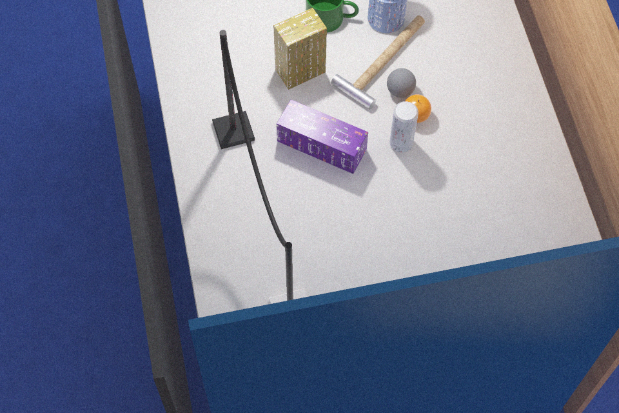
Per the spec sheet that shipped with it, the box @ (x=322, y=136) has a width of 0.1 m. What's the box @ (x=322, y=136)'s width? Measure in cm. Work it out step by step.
True size ≈ 10.0 cm (from the question)
No estimate is needed, so the answer is 10.0 cm.
